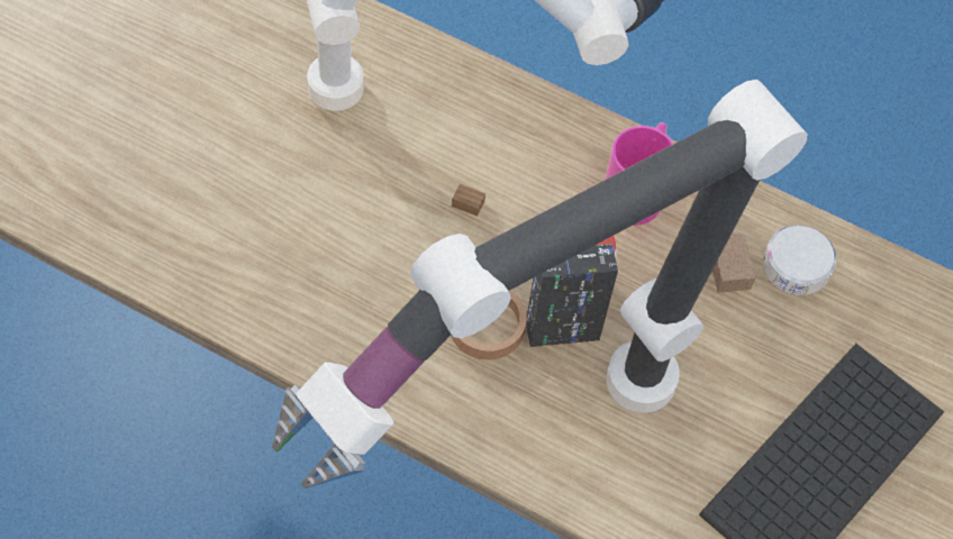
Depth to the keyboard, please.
Approximately 1.8 m
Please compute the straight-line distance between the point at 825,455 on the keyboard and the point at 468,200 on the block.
Approximately 0.53 m
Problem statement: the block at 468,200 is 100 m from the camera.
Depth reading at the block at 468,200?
That 100 m doesn't fit this picture. I'd estimate 1.94 m.
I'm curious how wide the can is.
Approximately 0.08 m
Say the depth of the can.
Approximately 1.91 m
